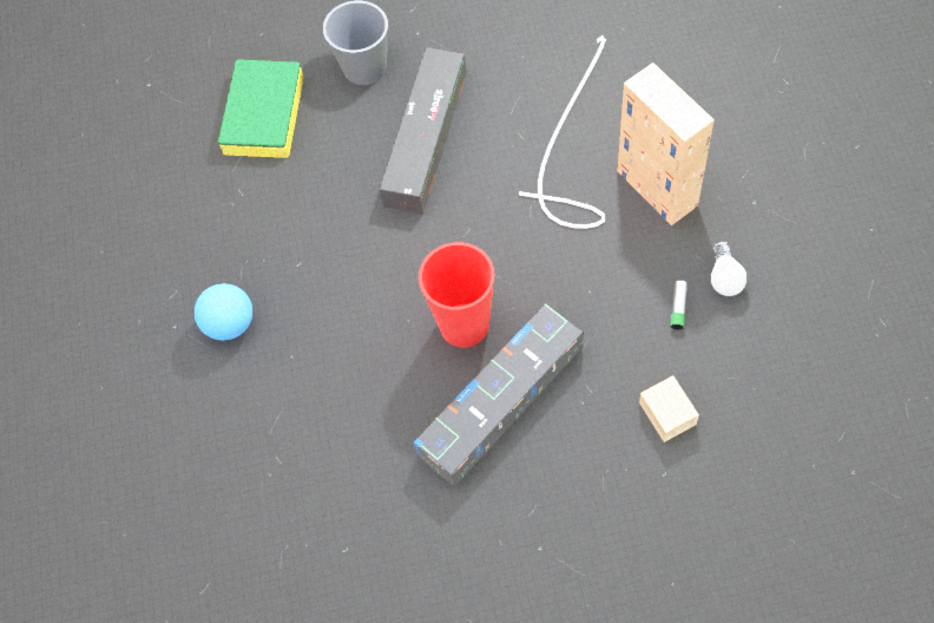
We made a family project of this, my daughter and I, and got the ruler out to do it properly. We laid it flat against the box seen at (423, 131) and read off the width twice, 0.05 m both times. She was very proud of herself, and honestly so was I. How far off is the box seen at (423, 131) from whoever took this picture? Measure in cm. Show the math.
Actual span = 5.0 cm (given)
Endpoints: (401, 123), (446, 137)
Apparent span = √((446 - 401)² + (137 - 123)²) = 47 px
Focal length ≈ 1260 px
Distance = focal length × actual span / apparent span = 1260 × 5.0 / 47 = 134.0 cm
